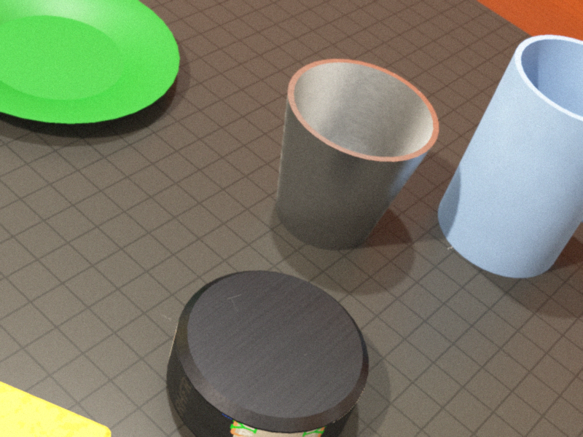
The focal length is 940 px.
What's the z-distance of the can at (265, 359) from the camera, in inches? 15.5 inches
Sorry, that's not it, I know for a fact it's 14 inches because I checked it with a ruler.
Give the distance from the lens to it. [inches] 14 inches
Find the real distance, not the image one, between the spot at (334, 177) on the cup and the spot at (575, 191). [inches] 4.4 inches
